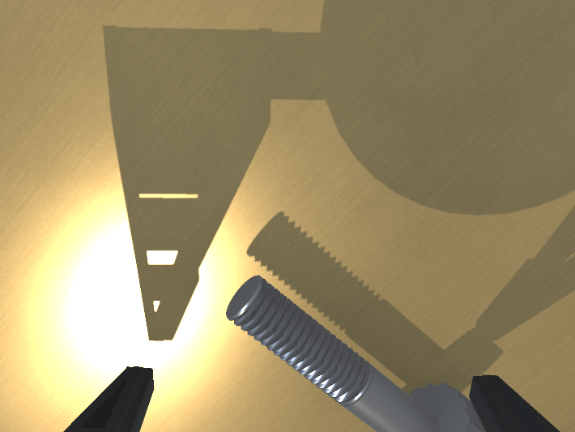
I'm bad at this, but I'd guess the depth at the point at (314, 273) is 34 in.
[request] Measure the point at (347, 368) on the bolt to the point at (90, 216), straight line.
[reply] It comes to 2.7 in.
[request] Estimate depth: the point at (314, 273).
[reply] Maybe 5.1 in.
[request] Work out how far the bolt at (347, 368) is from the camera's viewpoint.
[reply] Close to 4.7 in.
